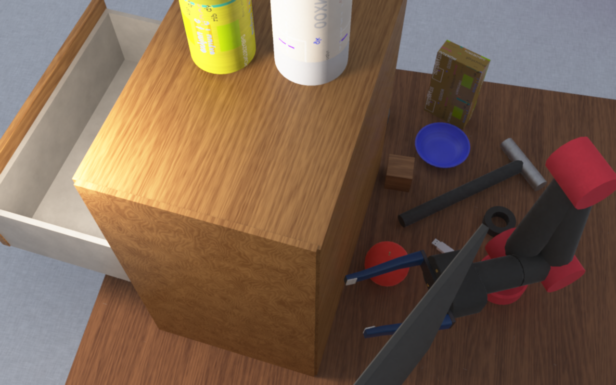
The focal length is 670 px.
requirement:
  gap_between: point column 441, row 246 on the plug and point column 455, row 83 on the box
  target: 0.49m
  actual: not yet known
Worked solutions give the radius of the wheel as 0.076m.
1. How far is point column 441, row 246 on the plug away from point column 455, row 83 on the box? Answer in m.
about 0.301m
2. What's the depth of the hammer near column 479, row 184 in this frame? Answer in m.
about 1.229m
